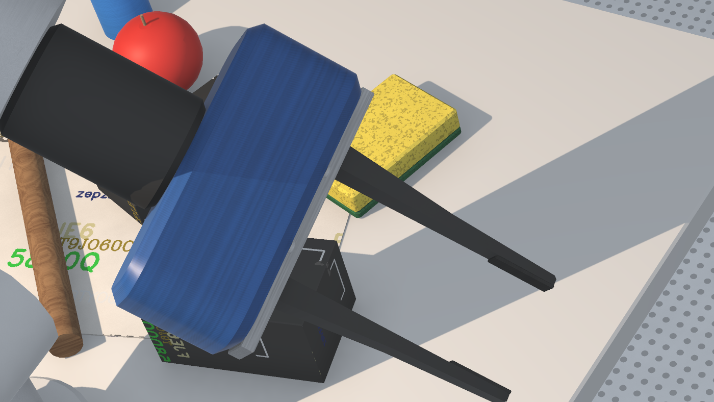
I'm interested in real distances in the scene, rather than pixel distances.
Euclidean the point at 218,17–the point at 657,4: 1208 mm
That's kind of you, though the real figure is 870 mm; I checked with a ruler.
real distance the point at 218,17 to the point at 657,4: 870 mm
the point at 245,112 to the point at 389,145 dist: 421 mm
